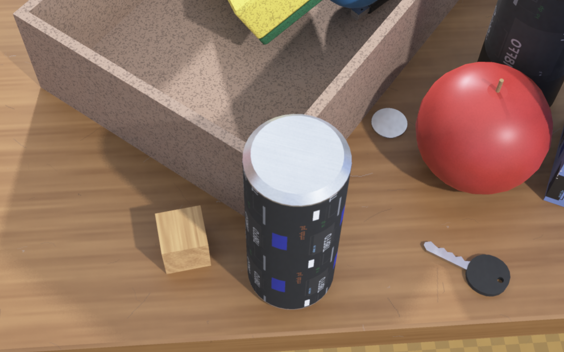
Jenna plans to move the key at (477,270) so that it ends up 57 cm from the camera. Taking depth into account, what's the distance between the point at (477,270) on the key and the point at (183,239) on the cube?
Estimated: 18.1 cm.
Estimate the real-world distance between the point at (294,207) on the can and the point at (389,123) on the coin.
Approximately 20 cm.
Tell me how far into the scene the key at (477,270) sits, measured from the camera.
I'd estimate 50.8 cm.
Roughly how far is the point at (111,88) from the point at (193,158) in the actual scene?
They're about 6.7 cm apart.
